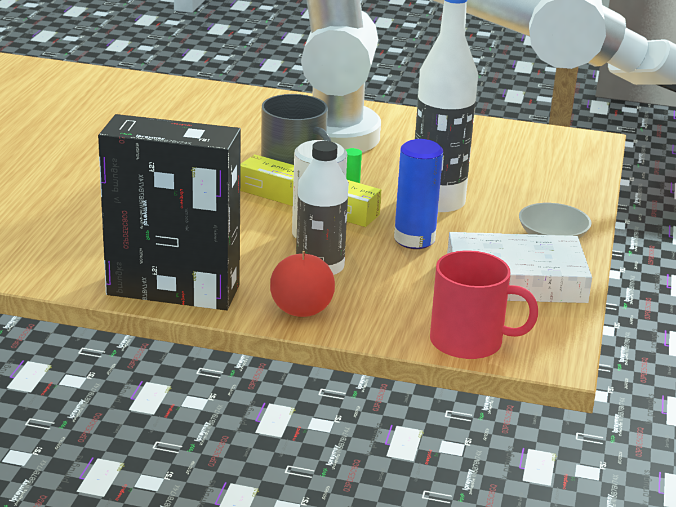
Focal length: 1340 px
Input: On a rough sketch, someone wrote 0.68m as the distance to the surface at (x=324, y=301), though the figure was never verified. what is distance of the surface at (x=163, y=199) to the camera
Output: 1.5m
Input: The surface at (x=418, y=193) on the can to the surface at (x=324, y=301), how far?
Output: 0.22m
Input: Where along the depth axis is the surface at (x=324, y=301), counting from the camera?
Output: 1.53m
